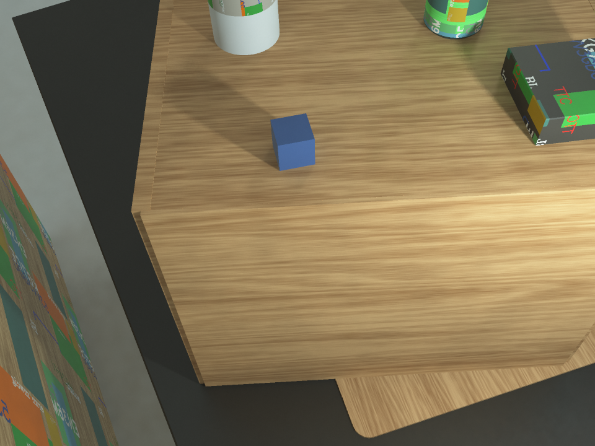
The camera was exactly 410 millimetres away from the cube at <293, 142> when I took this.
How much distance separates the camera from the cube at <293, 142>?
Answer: 410 millimetres
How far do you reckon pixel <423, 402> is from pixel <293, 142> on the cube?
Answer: about 335 millimetres
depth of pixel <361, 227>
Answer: about 432 millimetres
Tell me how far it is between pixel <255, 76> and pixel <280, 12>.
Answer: about 82 millimetres
